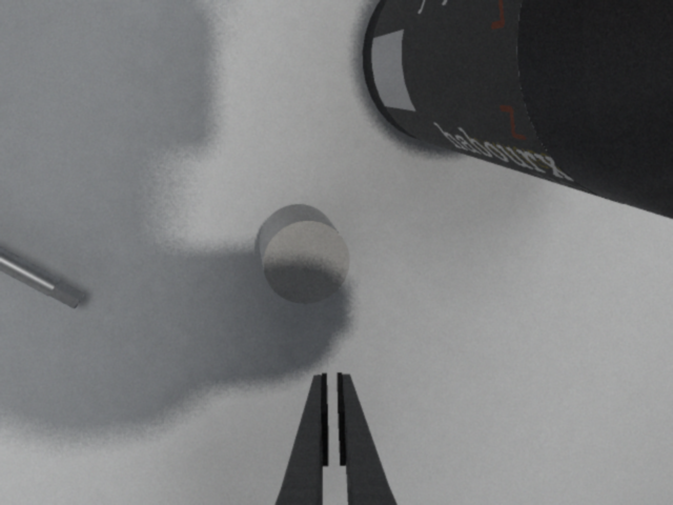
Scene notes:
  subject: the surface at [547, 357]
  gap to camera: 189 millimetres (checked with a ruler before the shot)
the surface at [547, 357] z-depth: 189 millimetres
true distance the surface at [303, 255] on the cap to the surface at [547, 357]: 97 millimetres
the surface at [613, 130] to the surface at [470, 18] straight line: 34 millimetres
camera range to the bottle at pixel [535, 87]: 68 millimetres
